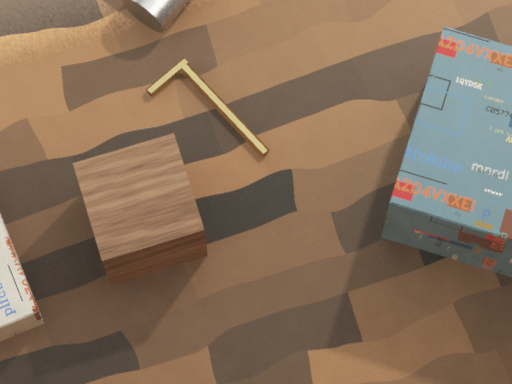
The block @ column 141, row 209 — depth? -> 87.7cm
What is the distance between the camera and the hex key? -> 94.2cm
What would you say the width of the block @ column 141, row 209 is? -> 5cm
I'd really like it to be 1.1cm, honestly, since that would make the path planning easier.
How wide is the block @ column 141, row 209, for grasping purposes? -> 5cm
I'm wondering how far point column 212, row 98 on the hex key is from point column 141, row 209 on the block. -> 8.9cm
